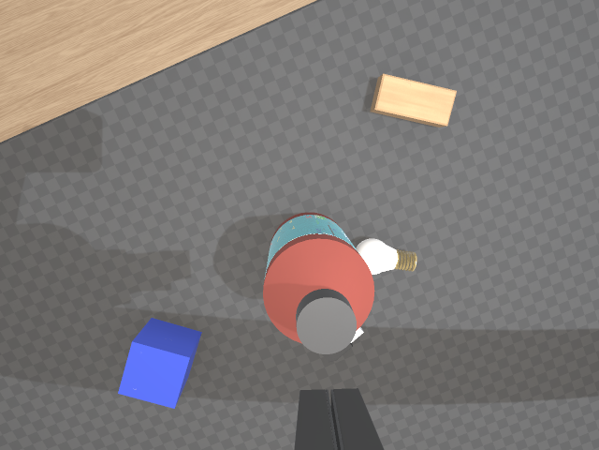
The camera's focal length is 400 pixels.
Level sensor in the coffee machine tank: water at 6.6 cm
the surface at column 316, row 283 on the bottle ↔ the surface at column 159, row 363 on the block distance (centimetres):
17.4
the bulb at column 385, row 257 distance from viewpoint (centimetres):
32.8
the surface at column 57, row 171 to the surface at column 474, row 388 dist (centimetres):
41.9
